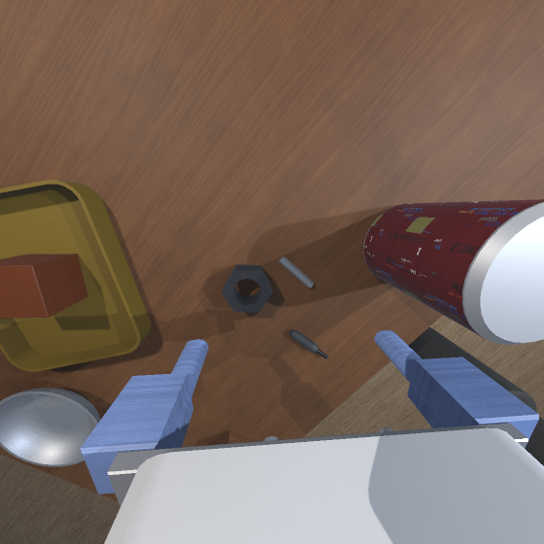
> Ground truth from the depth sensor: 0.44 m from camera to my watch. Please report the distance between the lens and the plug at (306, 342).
0.219 m or so.
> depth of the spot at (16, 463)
Depth: 1.095 m.
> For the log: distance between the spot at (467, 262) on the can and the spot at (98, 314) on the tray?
Roughly 0.278 m.
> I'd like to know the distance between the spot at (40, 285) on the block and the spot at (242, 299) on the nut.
Roughly 0.145 m.
